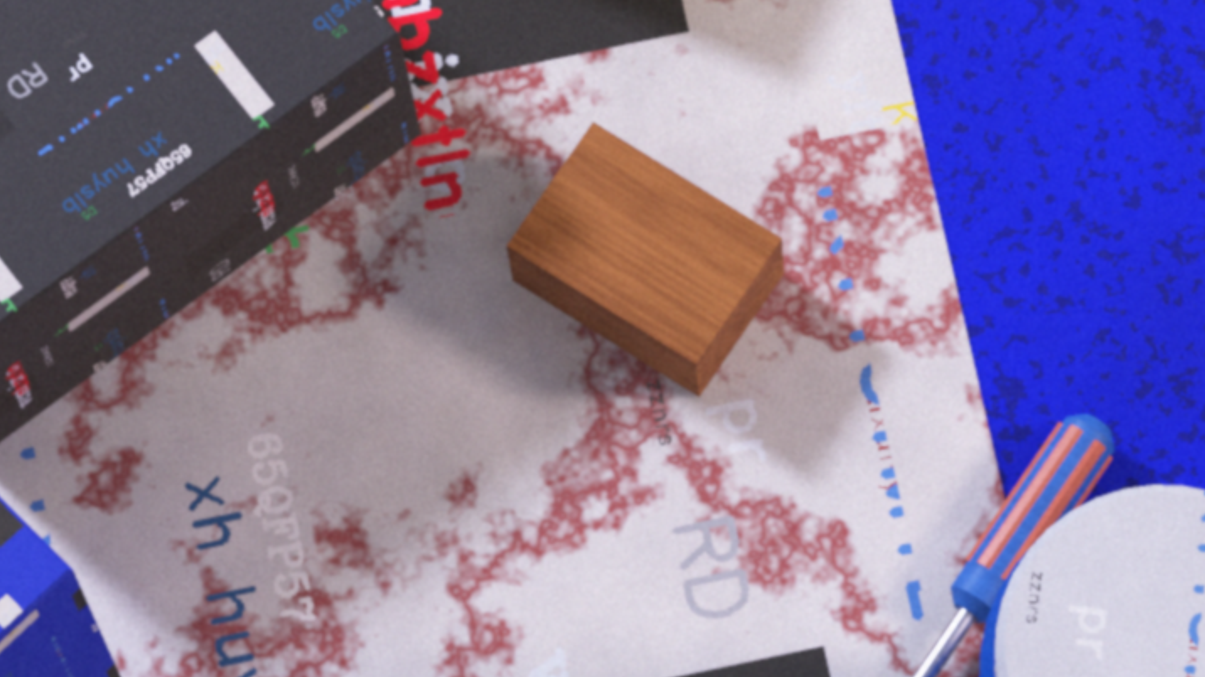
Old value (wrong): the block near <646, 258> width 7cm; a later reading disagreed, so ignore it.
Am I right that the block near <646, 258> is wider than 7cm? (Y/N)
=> N
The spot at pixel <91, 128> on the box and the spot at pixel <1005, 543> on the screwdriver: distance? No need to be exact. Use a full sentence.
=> From the spot at pixel <91, 128> on the box to the spot at pixel <1005, 543> on the screwdriver it is 23cm.
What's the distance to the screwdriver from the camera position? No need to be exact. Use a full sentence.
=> Along the camera's viewing axis, the screwdriver is 156cm out.
